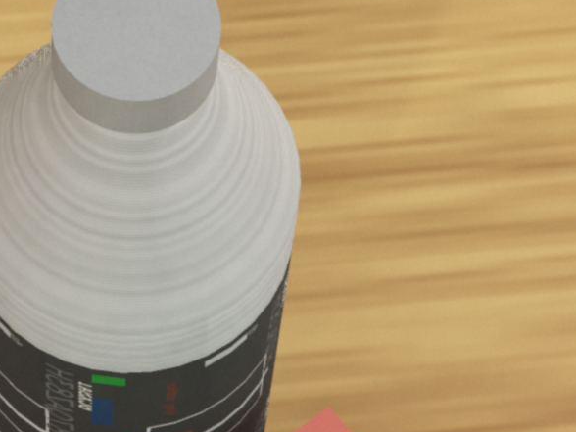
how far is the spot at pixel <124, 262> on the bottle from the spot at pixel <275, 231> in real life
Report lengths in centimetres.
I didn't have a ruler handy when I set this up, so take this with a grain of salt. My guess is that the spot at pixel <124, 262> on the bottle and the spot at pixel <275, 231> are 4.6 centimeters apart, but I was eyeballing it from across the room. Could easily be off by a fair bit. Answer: 3.3
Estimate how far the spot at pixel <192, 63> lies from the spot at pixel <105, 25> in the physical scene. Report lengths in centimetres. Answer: 1.7
